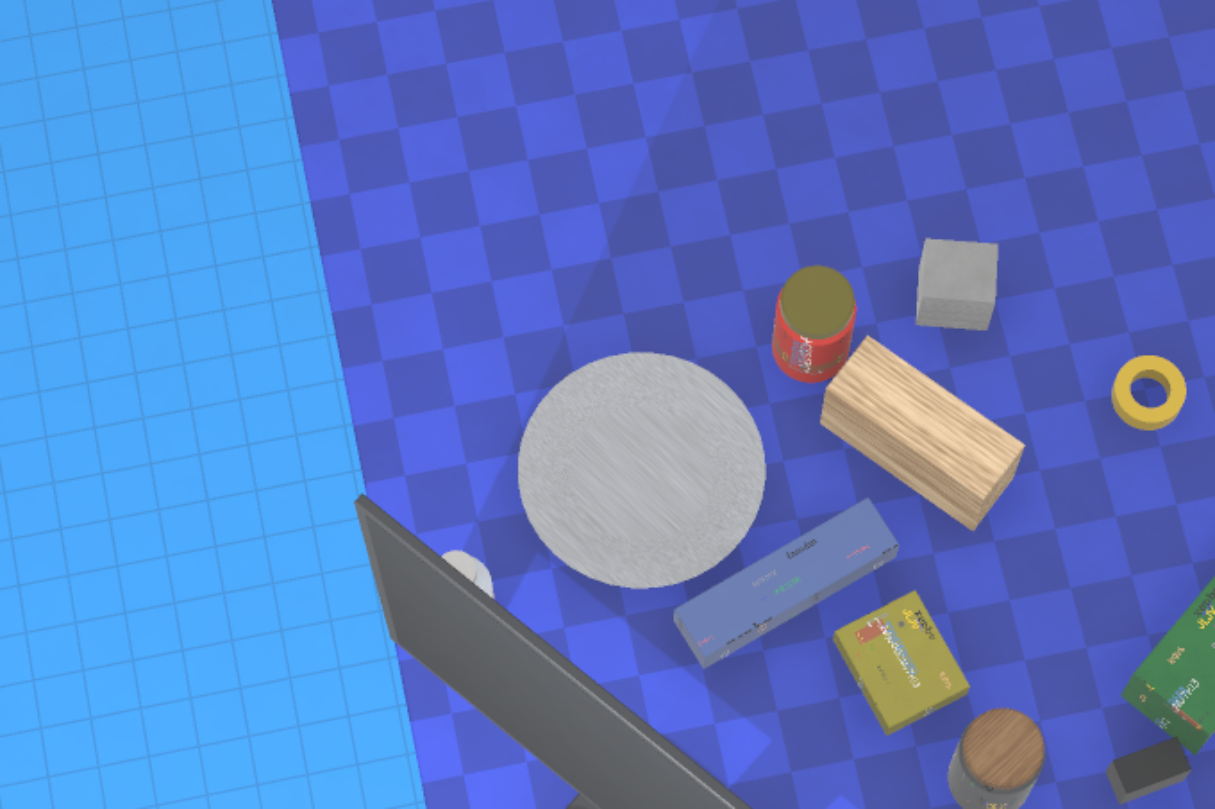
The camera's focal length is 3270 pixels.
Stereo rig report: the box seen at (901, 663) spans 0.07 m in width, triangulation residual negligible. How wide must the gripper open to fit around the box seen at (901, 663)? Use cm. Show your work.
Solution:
Real size ≈ 7.0 cm (your figure)
No estimate is needed, so the answer is 7.0 cm.
